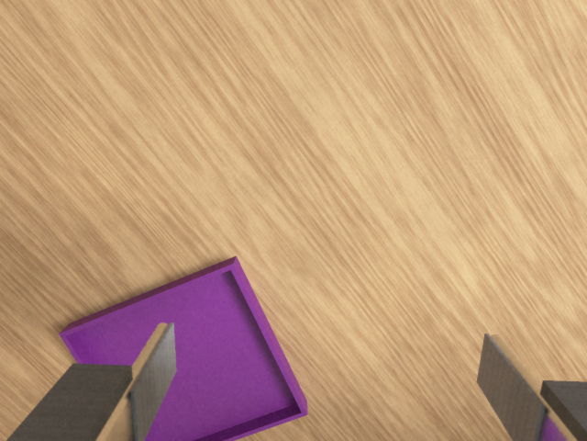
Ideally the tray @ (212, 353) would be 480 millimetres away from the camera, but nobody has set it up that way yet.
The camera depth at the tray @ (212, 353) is 306 millimetres.
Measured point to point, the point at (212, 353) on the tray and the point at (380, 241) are 142 millimetres apart.
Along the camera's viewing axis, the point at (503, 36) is 251 millimetres out.
